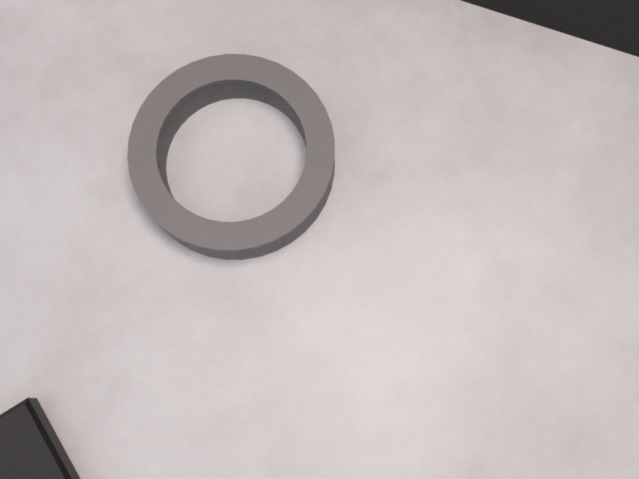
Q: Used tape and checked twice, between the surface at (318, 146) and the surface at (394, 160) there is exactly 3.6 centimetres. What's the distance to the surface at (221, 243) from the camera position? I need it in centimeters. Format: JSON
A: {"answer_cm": 28}
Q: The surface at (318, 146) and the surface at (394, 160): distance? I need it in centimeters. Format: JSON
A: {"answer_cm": 3.6}
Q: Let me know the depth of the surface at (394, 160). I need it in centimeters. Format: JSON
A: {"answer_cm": 30.6}
